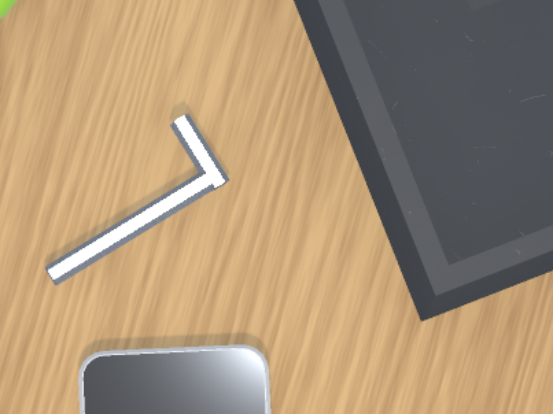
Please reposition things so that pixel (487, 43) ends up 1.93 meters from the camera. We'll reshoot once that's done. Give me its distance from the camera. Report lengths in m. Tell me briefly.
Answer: Looks like 1.77 meters.
